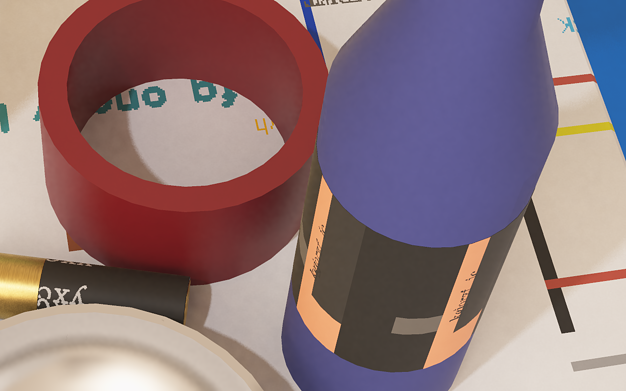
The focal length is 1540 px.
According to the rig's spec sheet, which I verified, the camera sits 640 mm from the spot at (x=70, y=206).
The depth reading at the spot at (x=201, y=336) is 598 mm.
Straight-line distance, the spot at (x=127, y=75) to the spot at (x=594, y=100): 220 mm.
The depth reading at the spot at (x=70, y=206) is 640 mm.
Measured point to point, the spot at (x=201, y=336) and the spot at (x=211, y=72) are 155 mm apart.
